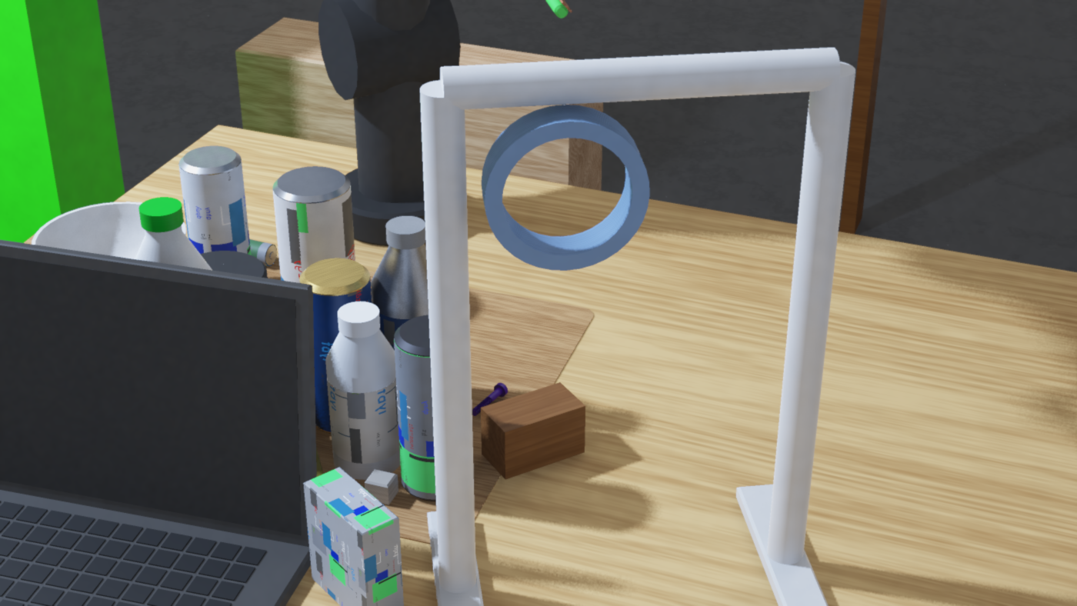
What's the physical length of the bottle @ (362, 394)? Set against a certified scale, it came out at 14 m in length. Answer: Roughly 14 cm. The 14 m figure must have the wrong number or unit.
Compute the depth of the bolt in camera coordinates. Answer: 130 cm
